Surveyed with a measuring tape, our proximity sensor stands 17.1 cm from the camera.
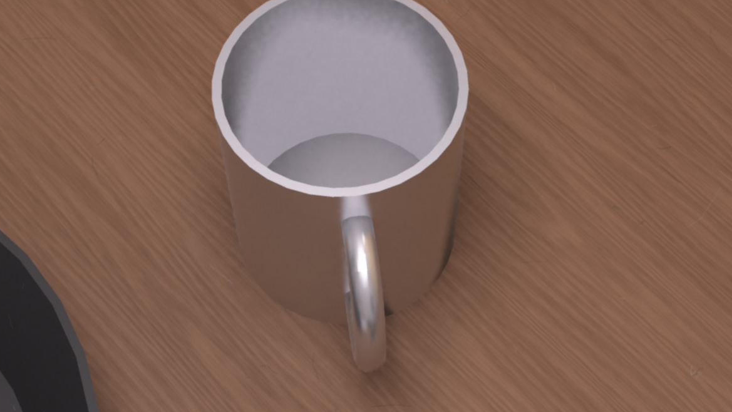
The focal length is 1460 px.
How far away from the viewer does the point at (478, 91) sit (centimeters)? 56.4 cm
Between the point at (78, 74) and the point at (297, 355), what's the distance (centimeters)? 14.8 cm
